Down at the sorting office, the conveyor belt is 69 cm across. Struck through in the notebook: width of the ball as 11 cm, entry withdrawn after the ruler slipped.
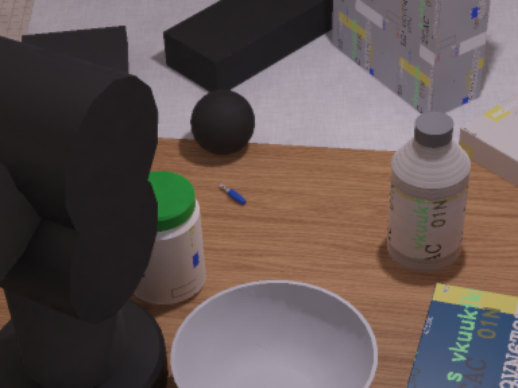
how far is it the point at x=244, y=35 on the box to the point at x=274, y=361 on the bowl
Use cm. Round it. The point at x=244, y=35 on the box and the point at x=274, y=361 on the bowl are 41 cm apart.
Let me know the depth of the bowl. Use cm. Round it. Along the camera's viewing axis, the bowl is 98 cm out.
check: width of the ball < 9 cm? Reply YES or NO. YES
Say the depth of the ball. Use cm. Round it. The ball has a depth from the camera of 112 cm.
